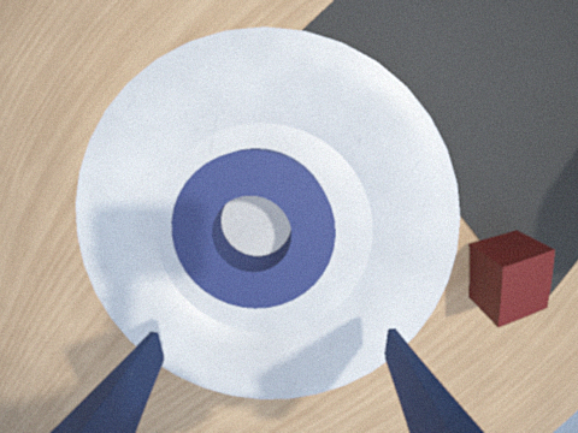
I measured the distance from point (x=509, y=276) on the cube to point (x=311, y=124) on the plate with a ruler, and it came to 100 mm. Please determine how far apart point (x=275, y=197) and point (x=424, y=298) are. 78 mm
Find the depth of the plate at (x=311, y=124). 120 mm
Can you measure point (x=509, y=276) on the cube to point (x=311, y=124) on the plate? 100 mm
